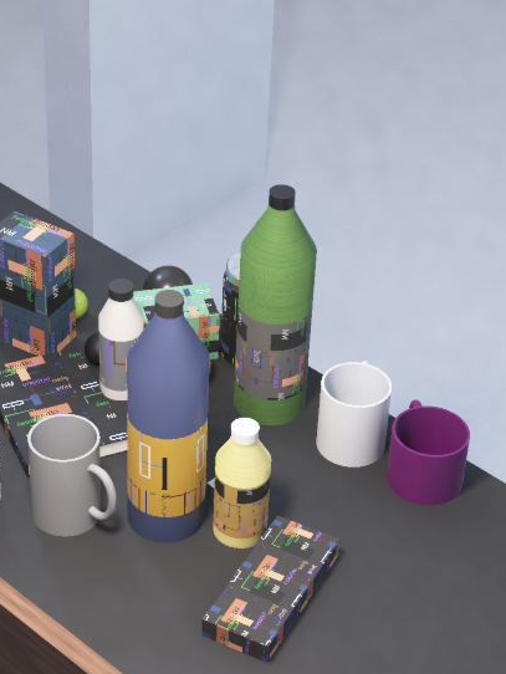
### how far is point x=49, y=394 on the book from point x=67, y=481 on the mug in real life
approx. 23 centimetres

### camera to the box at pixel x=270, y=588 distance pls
approx. 187 centimetres

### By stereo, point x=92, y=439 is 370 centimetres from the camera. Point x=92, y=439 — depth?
370 centimetres

